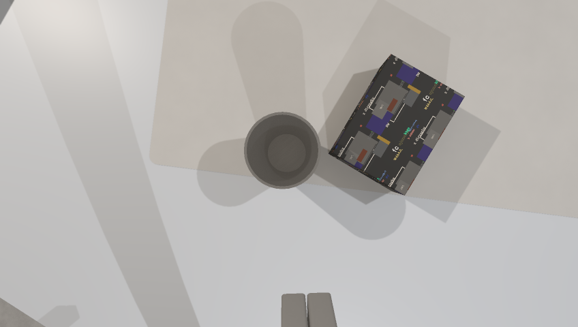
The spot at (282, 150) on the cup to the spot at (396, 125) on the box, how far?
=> about 0.154 m
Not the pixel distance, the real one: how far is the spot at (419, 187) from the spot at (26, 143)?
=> about 0.568 m
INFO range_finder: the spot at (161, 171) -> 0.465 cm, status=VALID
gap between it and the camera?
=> That 0.465 cm doesn't fit this picture. I'd estimate 0.465 m.
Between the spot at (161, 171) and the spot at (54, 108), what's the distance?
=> about 0.182 m
